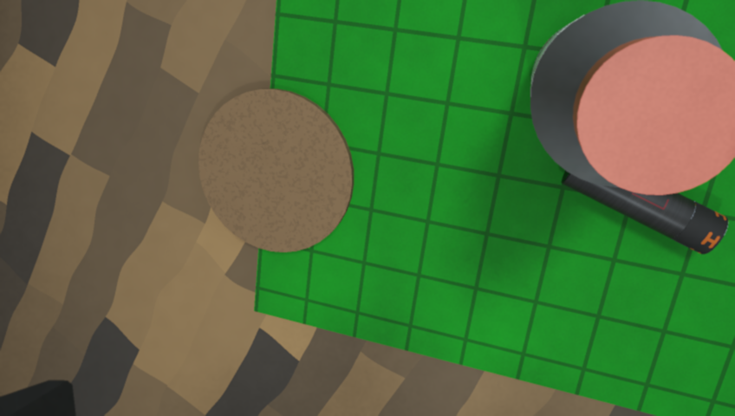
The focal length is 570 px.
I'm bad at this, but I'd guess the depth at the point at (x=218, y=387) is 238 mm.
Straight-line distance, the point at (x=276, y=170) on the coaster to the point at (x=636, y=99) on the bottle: 209 mm.
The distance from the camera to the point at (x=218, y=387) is 349 mm.
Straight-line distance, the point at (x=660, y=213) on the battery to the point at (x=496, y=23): 106 mm.
